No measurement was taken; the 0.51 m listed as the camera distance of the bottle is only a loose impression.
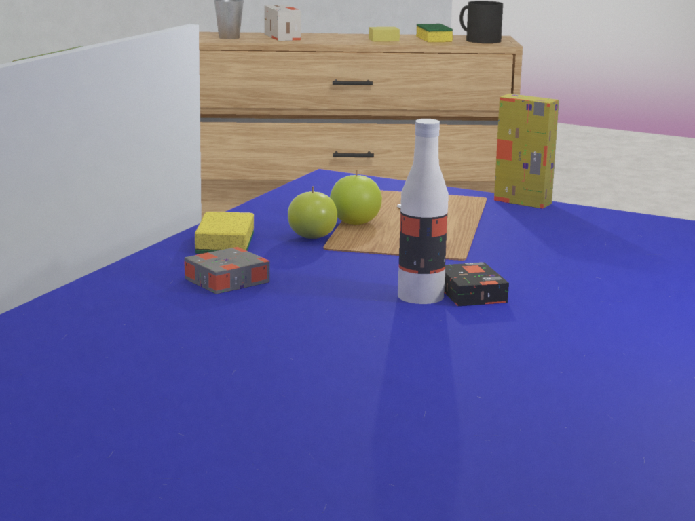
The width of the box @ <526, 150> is 0.09 m.
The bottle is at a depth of 1.69 m.
